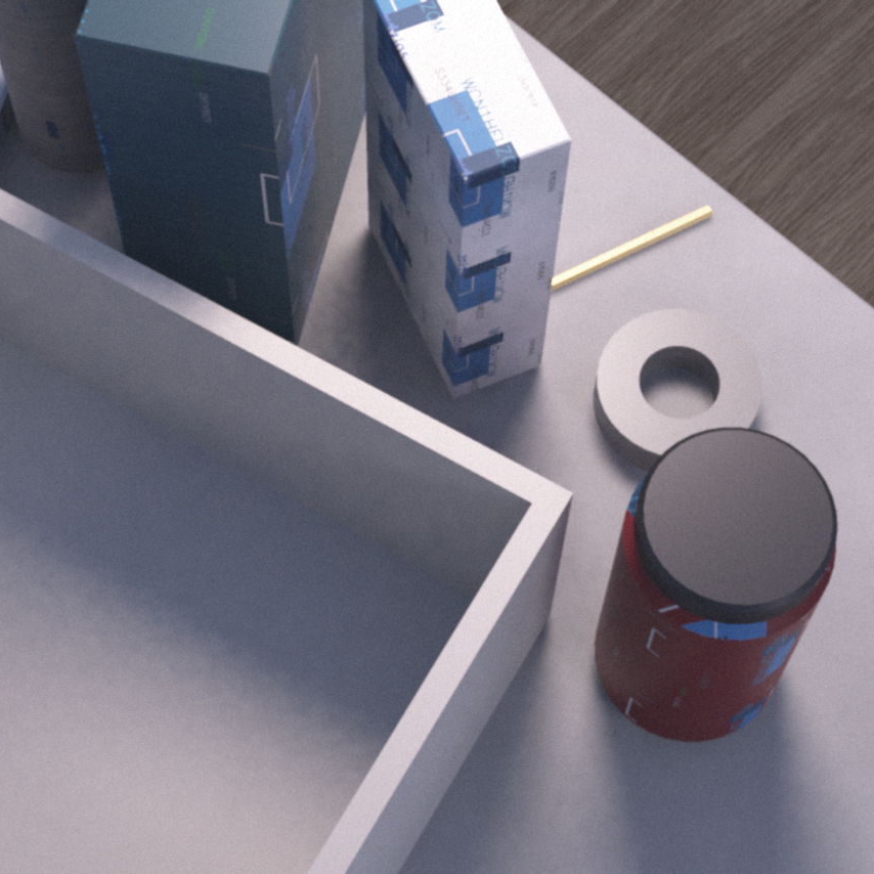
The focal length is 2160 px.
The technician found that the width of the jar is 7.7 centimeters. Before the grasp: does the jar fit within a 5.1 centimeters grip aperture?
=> No
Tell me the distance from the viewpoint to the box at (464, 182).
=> Approximately 81.1 centimeters
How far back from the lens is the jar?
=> Approximately 77.7 centimeters
